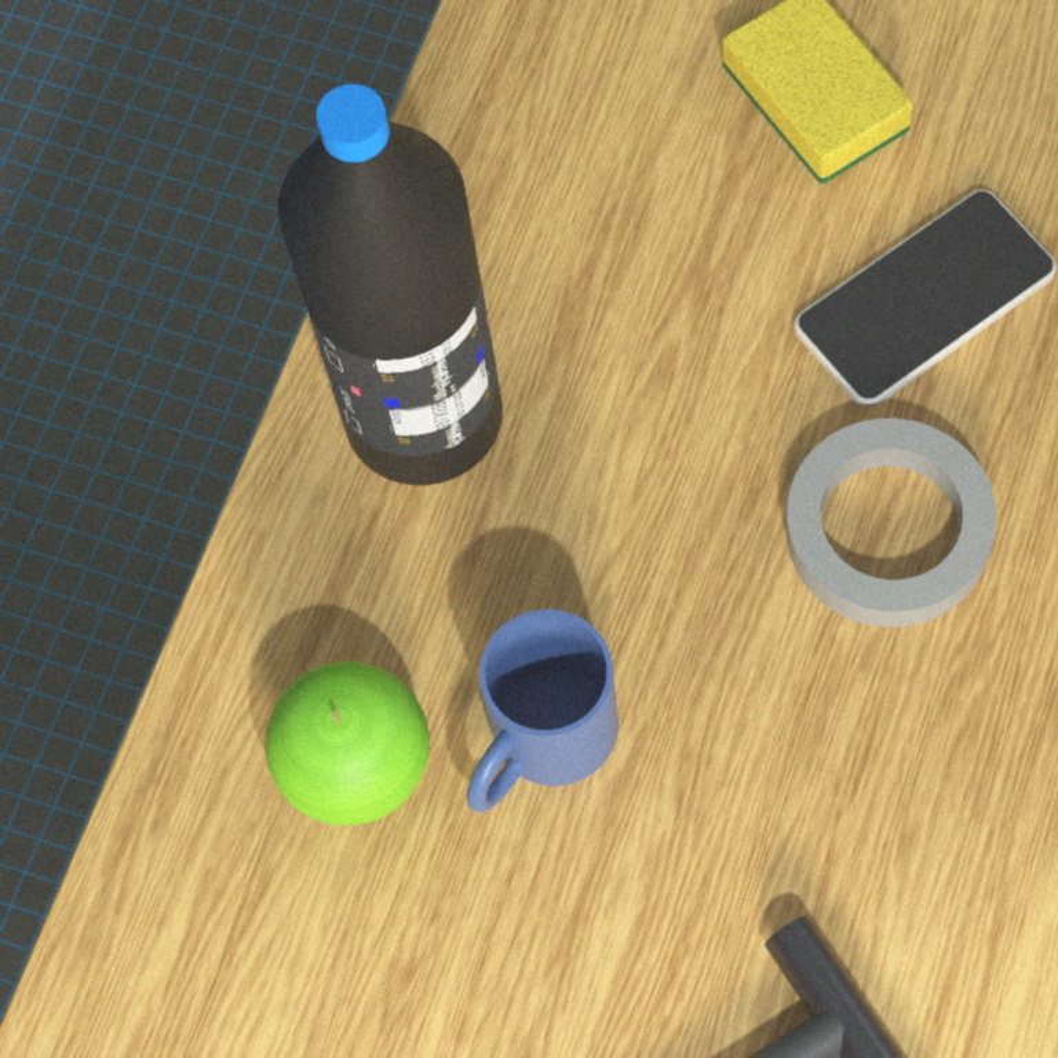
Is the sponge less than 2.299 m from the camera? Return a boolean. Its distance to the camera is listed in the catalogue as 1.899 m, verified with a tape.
True
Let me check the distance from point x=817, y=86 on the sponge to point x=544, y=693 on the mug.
0.508 m
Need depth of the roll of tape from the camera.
1.8 m
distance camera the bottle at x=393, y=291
1.545 m
